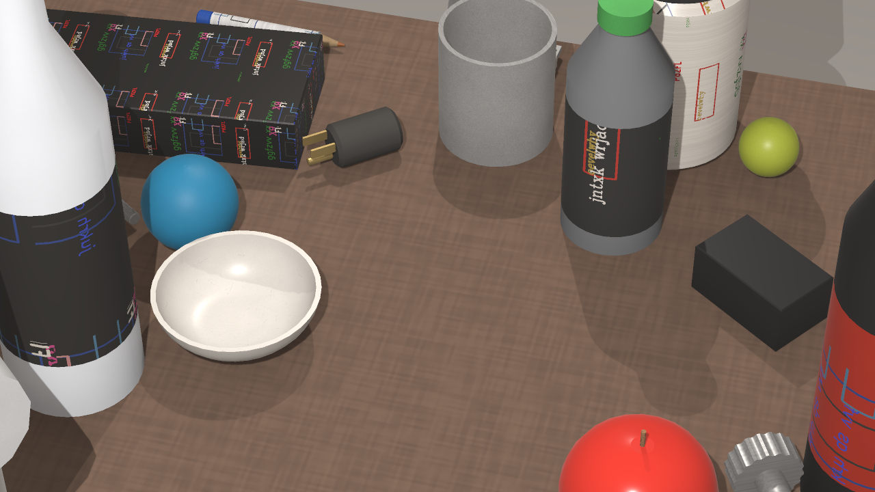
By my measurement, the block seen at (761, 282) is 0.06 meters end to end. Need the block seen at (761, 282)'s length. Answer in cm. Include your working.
Physical size = 6.0 cm (as stated)
Answer: 6.0 cm
